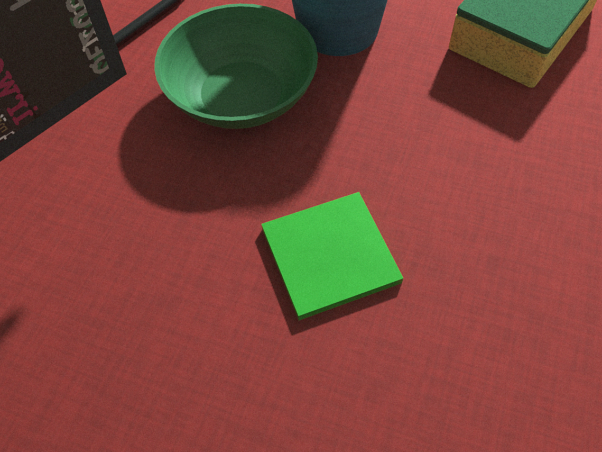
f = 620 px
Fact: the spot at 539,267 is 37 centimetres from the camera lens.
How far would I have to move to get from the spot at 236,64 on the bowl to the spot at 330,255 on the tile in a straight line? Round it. 17 centimetres
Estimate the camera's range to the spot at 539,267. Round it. 37 centimetres
